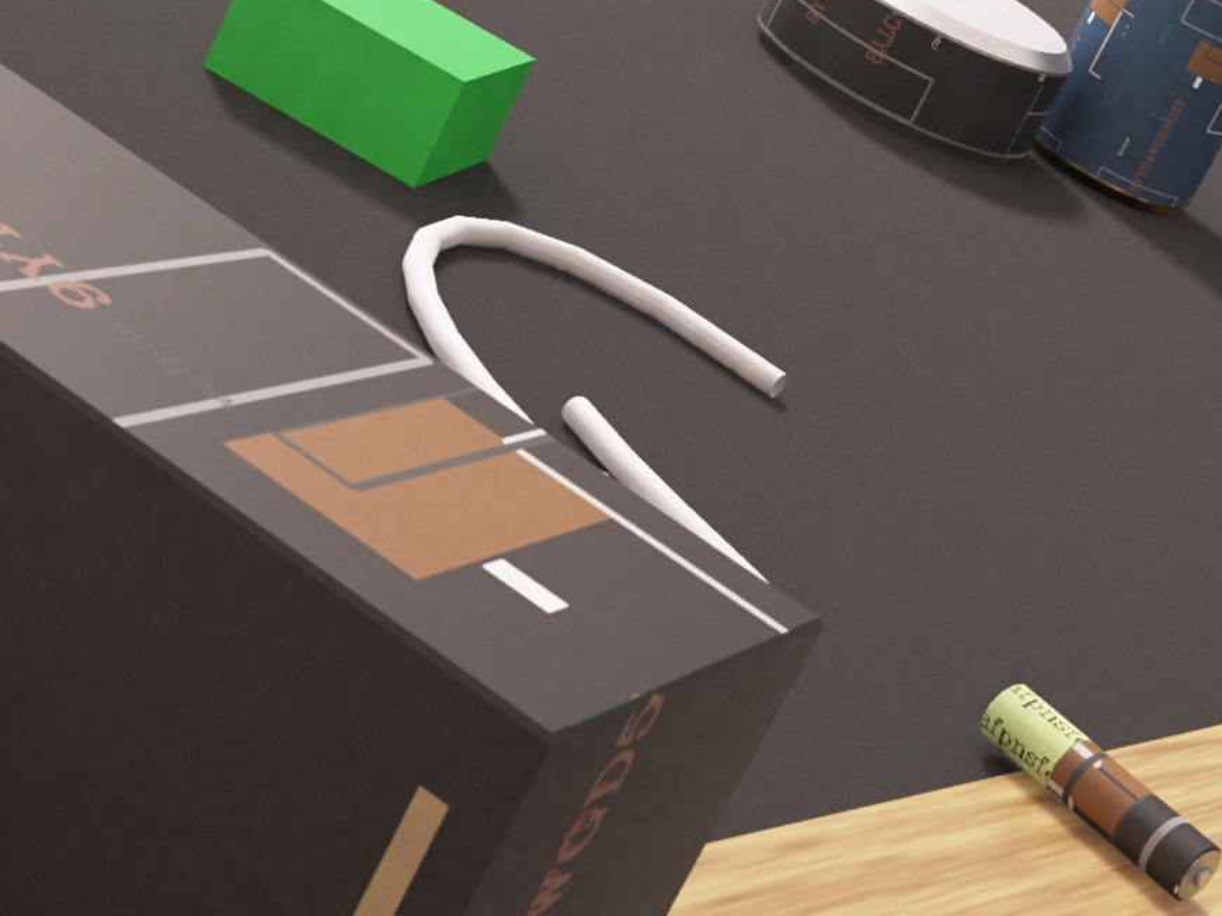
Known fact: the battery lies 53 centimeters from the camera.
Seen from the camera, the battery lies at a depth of 53 centimeters.
